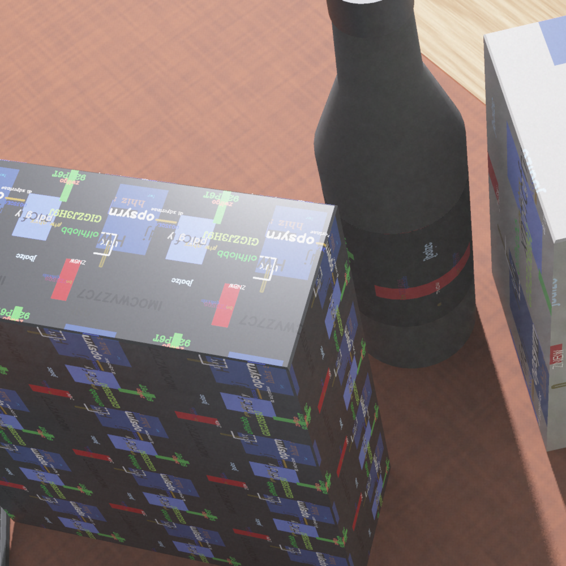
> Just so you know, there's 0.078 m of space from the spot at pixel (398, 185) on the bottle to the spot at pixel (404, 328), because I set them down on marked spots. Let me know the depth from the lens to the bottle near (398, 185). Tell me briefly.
The bottle near (398, 185) is at a depth of 0.378 m.
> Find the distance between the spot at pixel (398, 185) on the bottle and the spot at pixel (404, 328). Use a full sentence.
As the crow flies, the spot at pixel (398, 185) on the bottle to the spot at pixel (404, 328) is 0.078 m.
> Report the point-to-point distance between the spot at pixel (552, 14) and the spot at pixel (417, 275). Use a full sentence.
The direct distance between the spot at pixel (552, 14) and the spot at pixel (417, 275) works out to 0.842 m.
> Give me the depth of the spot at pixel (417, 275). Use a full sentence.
The depth at the spot at pixel (417, 275) is 0.416 m.
